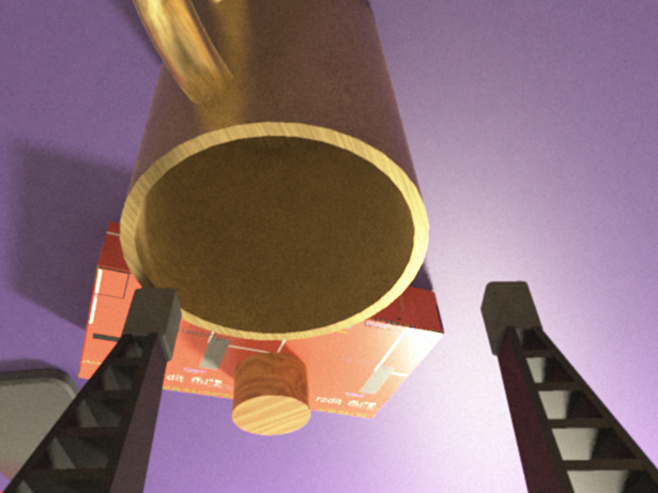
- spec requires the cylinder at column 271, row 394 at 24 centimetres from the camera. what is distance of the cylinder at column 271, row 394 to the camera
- 25.4 centimetres
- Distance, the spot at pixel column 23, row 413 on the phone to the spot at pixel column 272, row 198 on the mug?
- 22.1 centimetres
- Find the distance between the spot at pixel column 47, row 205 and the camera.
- 23.4 centimetres
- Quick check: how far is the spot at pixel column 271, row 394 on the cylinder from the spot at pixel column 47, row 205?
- 11.8 centimetres
